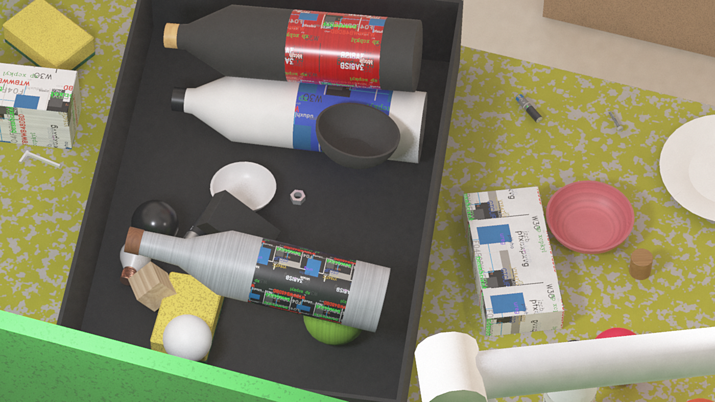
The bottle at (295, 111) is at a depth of 3.4 m.
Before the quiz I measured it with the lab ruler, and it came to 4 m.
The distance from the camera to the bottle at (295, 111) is 4 m.
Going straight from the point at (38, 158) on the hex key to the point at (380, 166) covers 0.5 m.
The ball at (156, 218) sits 3.9 m from the camera.
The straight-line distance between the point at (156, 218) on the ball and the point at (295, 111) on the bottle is 0.3 m.
